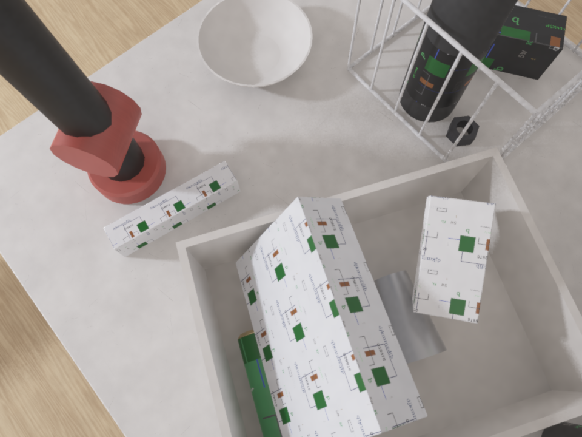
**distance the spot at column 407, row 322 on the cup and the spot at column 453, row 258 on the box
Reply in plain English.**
The distance is about 11.3cm.

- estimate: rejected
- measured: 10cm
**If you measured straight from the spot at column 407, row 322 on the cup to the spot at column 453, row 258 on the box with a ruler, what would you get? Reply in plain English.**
Straight line: 10cm.

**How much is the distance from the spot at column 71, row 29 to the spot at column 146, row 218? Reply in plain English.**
It comes to 138cm.

